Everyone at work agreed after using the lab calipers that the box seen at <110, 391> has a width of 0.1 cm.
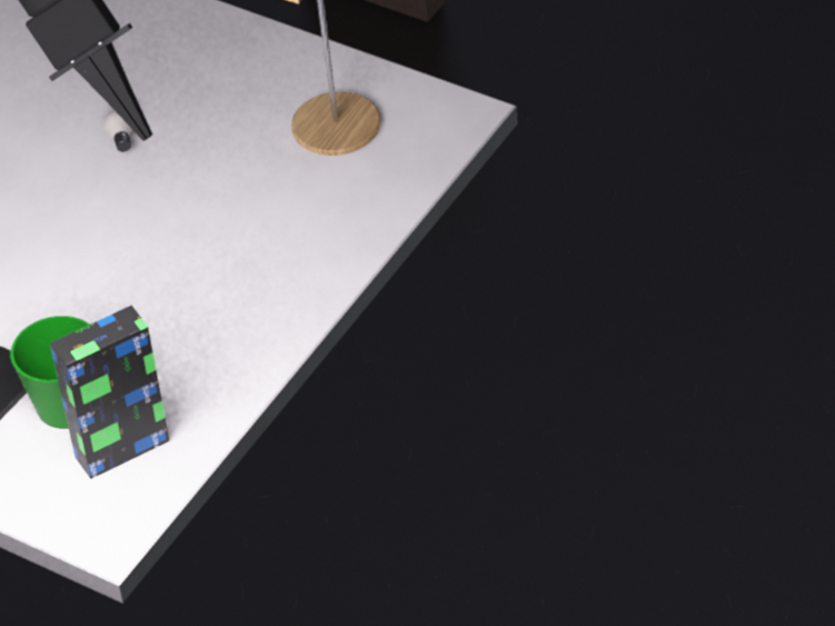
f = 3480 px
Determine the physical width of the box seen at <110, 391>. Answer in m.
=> 0.1 cm can't be right. It looks like about 0.1 m.
